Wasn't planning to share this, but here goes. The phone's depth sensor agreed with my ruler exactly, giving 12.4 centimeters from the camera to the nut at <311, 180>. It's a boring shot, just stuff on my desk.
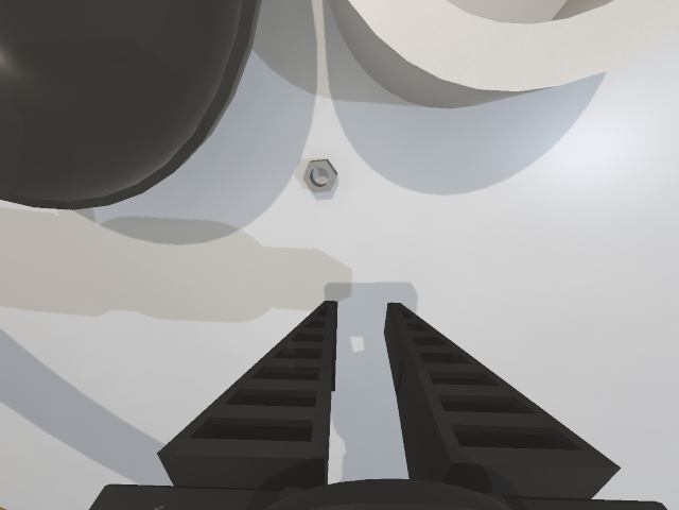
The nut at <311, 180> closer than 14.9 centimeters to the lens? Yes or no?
yes

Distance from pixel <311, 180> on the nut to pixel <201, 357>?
about 15.9 centimeters

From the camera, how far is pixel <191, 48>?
about 10.5 centimeters

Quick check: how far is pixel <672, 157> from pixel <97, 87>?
about 25.6 centimeters

